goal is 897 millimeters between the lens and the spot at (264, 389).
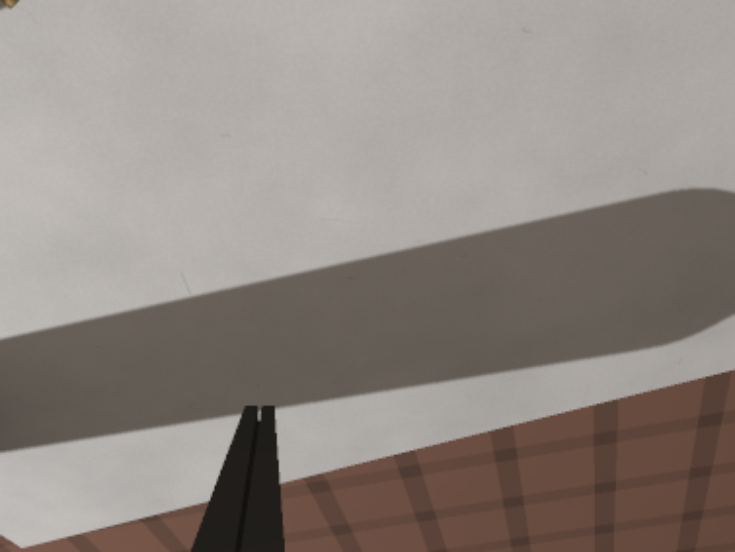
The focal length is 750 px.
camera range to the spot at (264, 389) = 243 millimeters
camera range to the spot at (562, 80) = 175 millimeters
